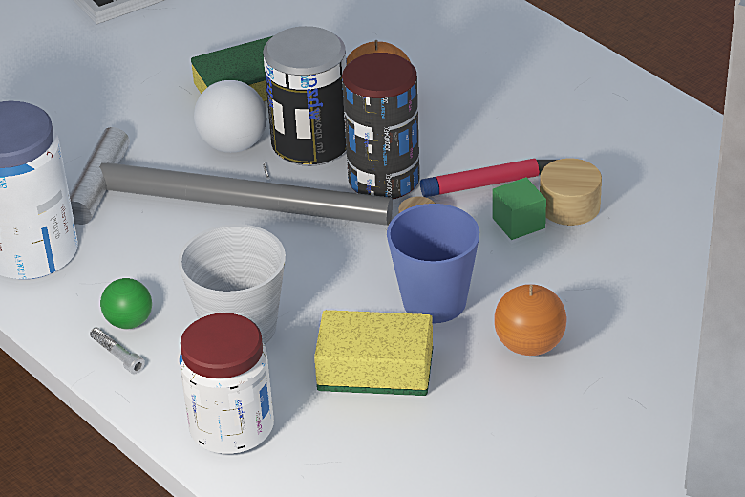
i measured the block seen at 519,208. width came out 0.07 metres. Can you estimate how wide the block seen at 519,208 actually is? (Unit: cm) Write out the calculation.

Physical size ≈ 7.0 cm (given)
So the width is 7.0 cm.
